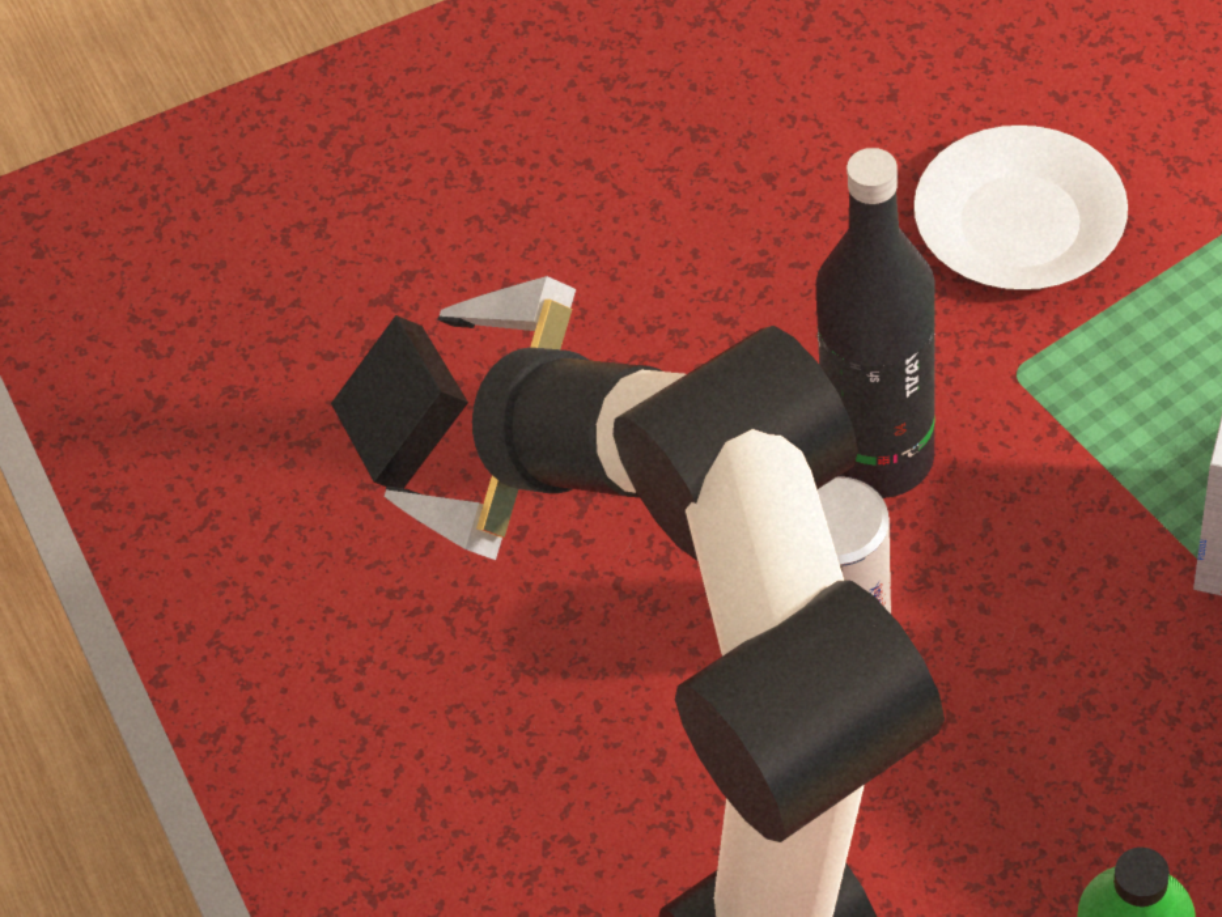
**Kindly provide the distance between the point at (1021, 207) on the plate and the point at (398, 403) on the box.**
0.63 m

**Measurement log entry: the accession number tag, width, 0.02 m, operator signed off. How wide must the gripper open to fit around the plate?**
0.15 m

